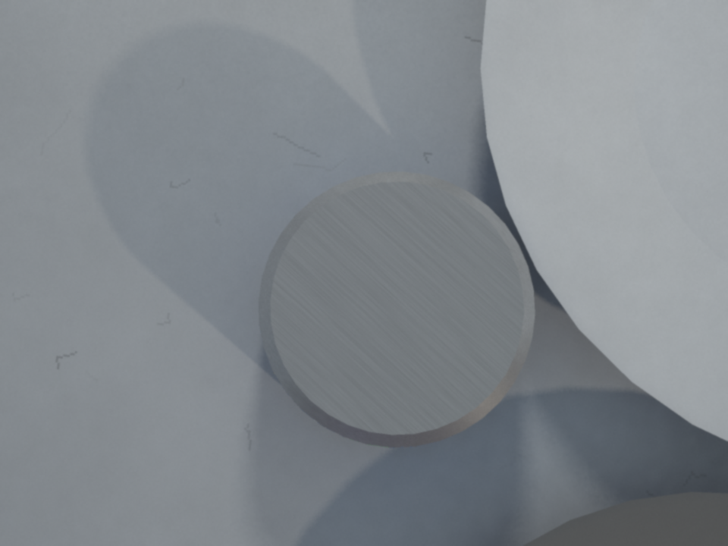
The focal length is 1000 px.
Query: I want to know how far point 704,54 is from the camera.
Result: 34.5 cm
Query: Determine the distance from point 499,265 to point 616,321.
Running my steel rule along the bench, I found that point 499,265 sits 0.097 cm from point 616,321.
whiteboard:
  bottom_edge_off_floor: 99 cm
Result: Roughly 4.4 cm. The 0.097 cm figure must have the wrong number or unit.
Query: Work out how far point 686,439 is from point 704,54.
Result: 13.1 cm
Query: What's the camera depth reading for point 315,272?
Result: 30.5 cm
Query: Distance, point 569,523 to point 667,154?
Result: 12.8 cm
